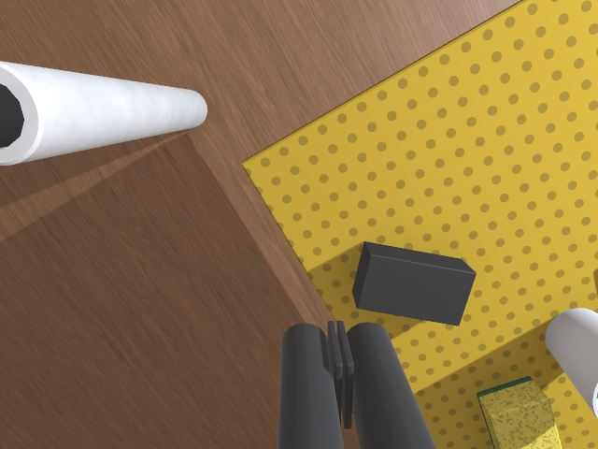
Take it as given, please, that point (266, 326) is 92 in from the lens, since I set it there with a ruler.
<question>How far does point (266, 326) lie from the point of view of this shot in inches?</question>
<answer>92 in</answer>
